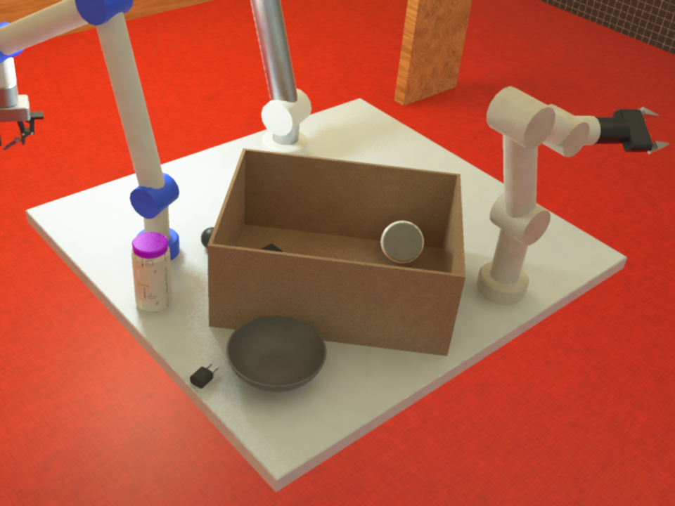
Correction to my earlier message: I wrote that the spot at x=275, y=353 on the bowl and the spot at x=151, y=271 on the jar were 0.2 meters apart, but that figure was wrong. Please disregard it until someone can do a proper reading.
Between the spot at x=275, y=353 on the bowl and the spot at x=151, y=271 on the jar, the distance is 0.24 meters.
